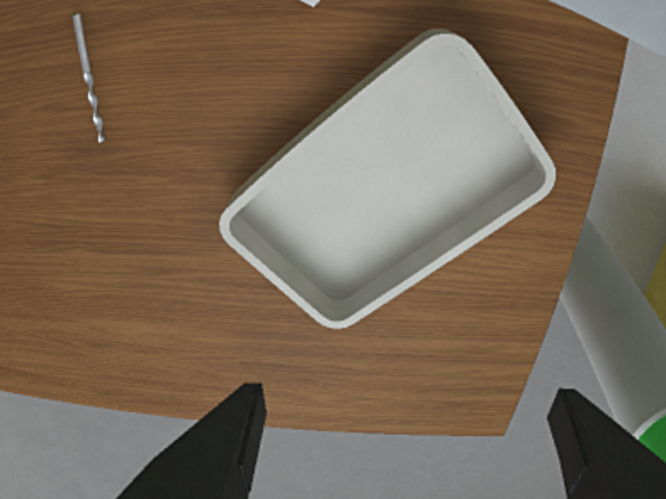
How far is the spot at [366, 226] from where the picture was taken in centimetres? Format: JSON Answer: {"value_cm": 27.4}
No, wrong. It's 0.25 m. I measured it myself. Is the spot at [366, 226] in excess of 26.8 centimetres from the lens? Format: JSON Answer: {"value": false}
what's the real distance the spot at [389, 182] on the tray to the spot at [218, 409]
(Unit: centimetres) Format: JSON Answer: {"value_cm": 15.8}
